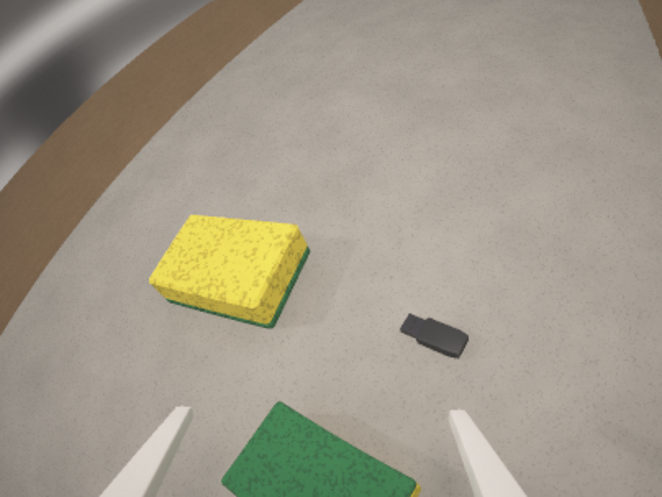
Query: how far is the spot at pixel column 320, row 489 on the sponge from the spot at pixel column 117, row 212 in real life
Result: Close to 14.9 in.
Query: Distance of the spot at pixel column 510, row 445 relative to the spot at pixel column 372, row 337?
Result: It's about 4.1 in.
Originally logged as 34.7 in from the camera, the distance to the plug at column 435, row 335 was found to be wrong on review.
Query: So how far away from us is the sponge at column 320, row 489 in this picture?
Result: About 7.1 in from the camera.
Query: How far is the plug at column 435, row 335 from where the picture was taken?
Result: Maybe 9.2 in.
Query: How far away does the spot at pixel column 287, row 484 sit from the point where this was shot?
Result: 7.3 in.
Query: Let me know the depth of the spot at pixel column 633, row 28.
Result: About 15.7 in from the camera.
